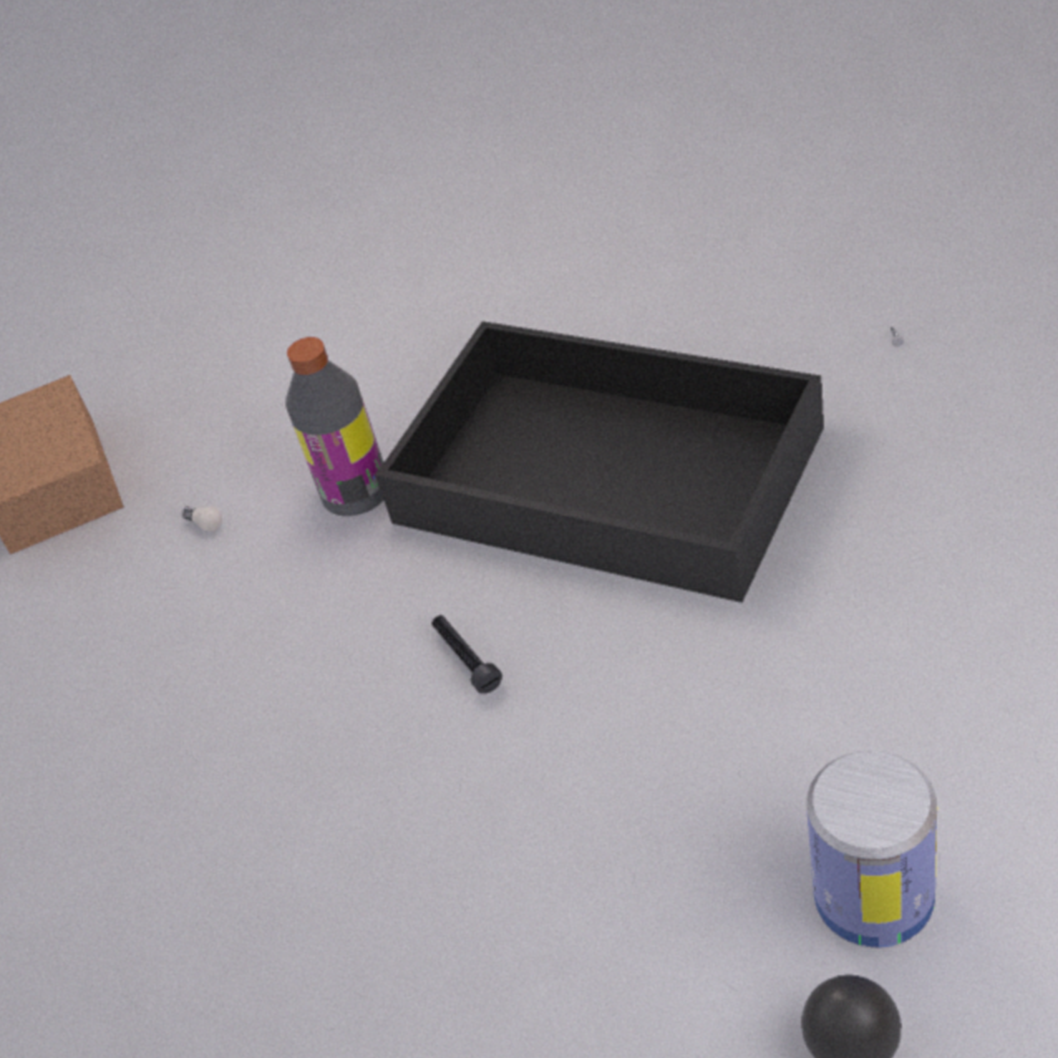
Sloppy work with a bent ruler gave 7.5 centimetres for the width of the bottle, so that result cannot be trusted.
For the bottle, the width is 5.9 centimetres.
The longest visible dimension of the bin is 31.4 centimetres.
